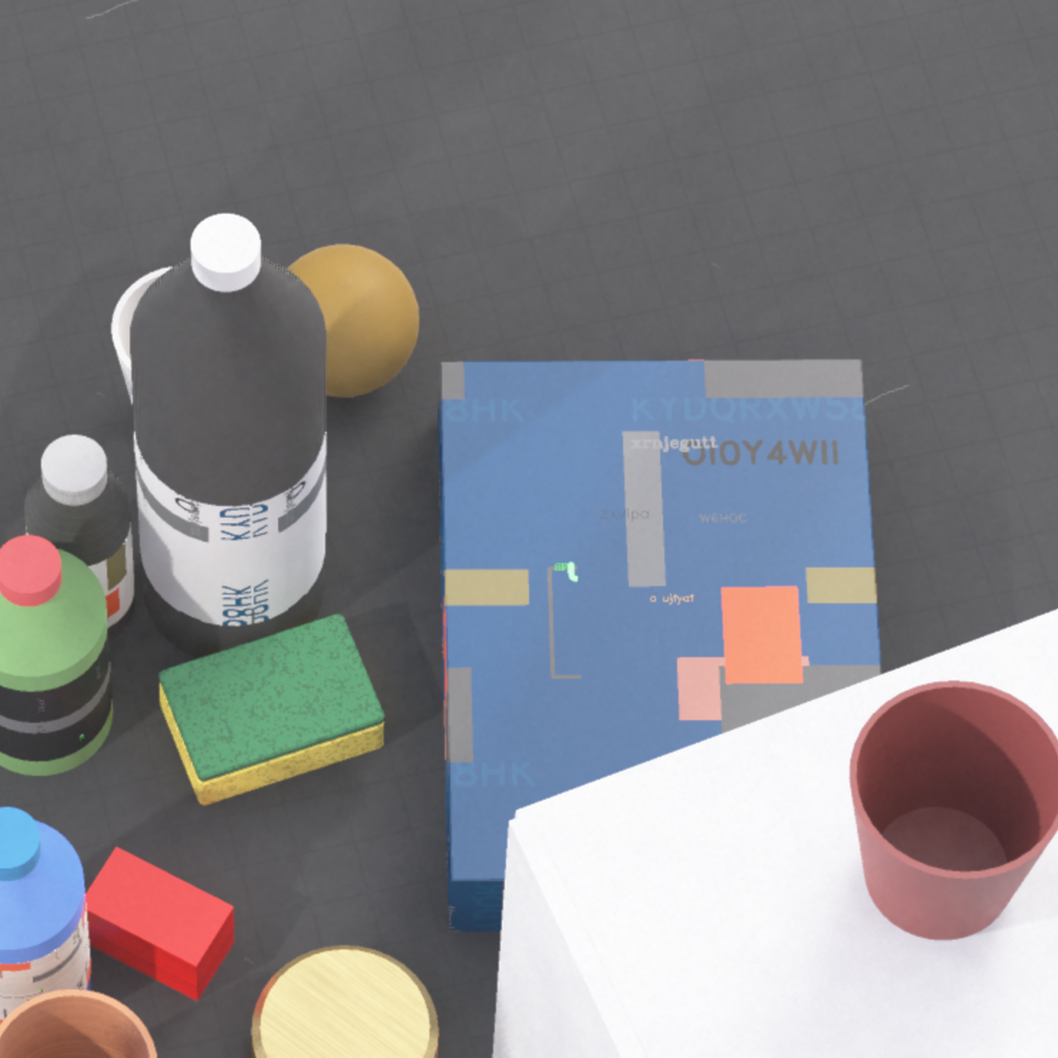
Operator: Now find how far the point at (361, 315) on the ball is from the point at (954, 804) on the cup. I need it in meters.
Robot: roughly 0.51 m
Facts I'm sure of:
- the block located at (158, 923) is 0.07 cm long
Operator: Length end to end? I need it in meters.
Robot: 0.07 cm can't be right. It looks like about 0.07 m.
